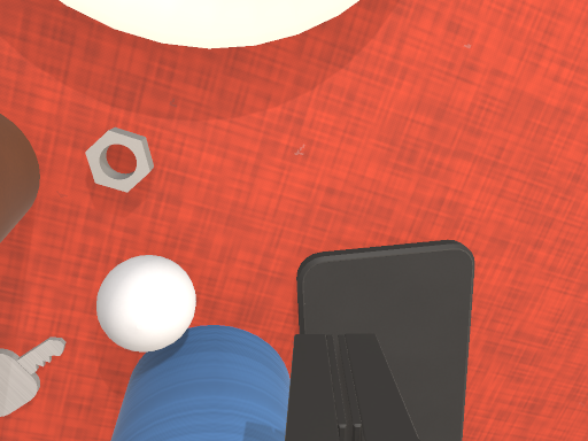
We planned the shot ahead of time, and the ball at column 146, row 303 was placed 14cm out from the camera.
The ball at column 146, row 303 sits 14cm from the camera.
